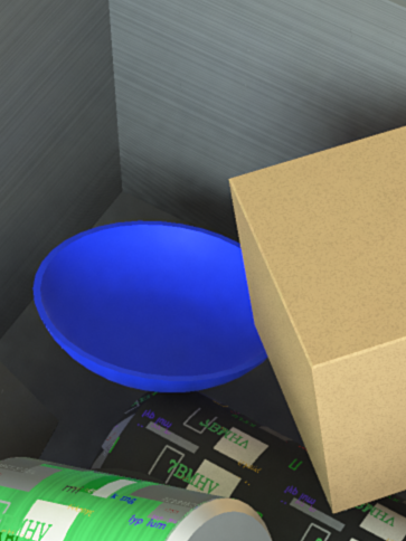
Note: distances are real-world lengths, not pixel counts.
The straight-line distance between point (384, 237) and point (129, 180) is 0.276 meters.
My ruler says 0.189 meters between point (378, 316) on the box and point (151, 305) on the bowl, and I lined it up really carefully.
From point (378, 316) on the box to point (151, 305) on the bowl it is 0.189 meters.
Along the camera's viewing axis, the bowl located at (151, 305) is 0.825 meters out.
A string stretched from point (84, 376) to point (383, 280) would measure 0.253 meters.
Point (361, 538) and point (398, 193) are 0.141 meters apart.
